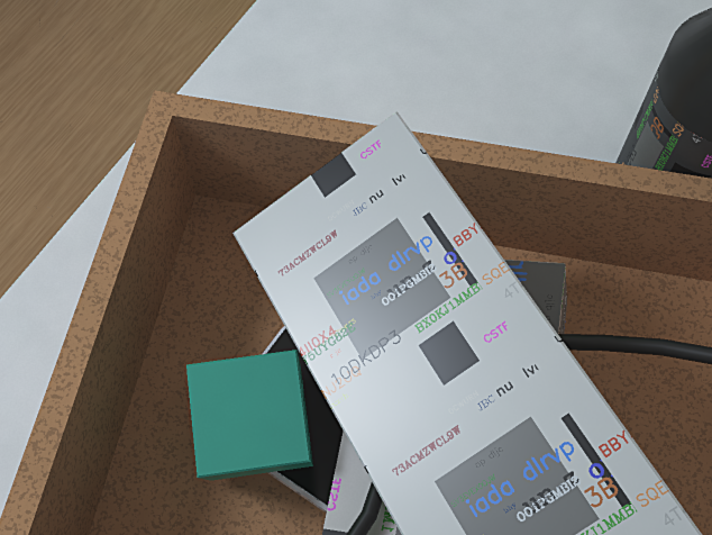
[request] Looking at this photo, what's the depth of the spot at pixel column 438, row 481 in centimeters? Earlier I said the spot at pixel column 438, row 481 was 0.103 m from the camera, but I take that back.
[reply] Its depth is about 30.5 centimeters.
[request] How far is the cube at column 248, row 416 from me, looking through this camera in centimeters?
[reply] 38.7 centimeters.
